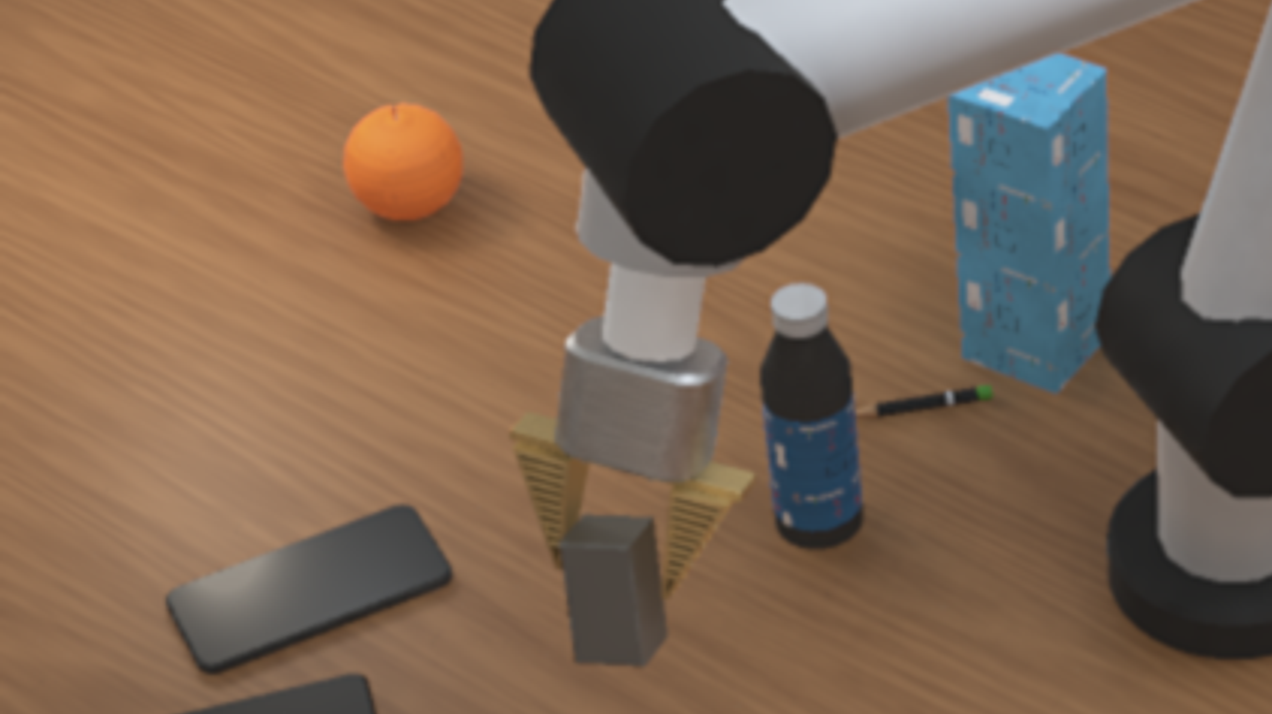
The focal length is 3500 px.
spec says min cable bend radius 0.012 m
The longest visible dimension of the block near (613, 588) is 0.07 m.
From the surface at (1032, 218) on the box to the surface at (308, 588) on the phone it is 0.46 m.
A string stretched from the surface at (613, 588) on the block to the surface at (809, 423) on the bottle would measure 0.24 m.
